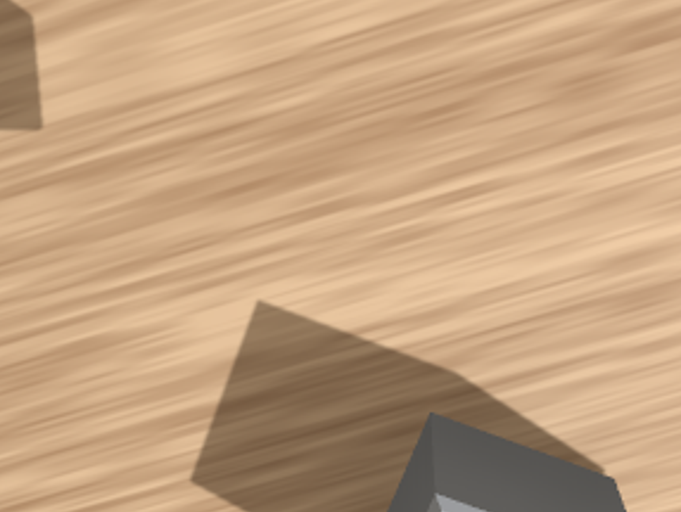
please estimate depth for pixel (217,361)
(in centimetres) Approx. 20.3cm
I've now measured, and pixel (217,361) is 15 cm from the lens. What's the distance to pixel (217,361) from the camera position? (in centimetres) 15cm
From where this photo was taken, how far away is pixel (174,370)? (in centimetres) Approx. 15.1cm
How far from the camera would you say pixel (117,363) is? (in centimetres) Approx. 15.1cm
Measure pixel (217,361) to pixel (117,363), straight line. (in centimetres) Approx. 1.1cm
